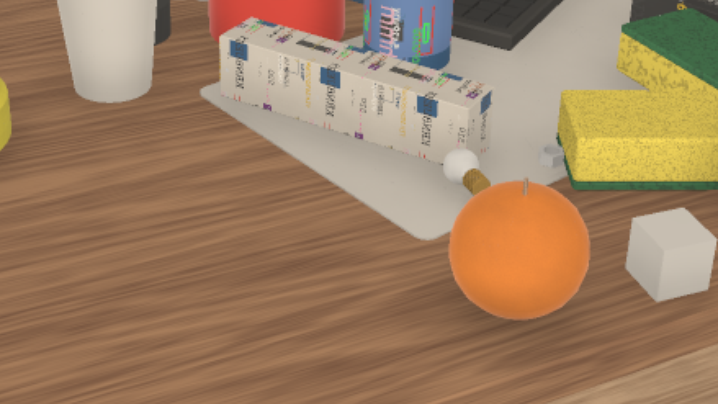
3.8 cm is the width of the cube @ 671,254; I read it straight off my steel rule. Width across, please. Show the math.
True span = 3.8 cm (from the question)
No estimate is needed, so the answer is 3.8 cm.
